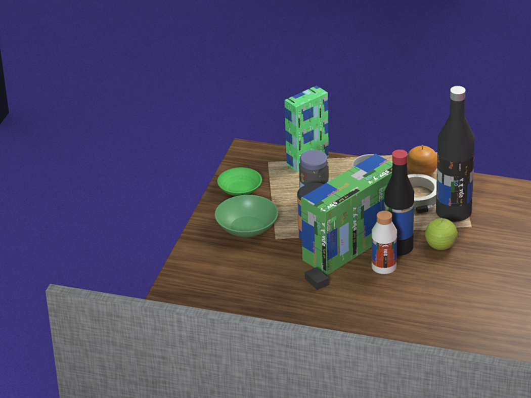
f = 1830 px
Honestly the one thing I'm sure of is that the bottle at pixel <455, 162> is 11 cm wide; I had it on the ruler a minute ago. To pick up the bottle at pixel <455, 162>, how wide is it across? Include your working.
Physical size = 11.0 cm (your figure)
No estimate is needed, so the answer is 11.0 cm.
